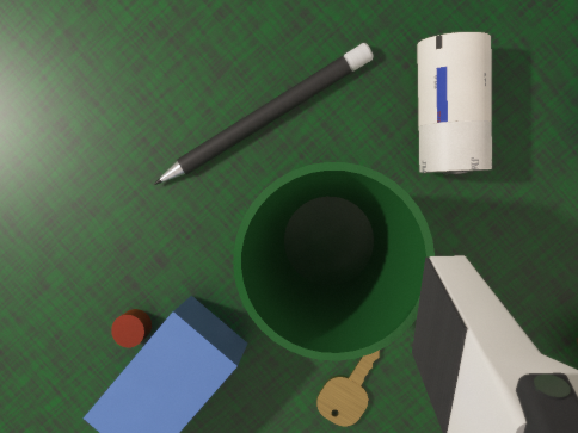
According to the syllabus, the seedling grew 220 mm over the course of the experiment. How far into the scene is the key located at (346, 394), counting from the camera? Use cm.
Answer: 31.4
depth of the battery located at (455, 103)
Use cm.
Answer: 27.5
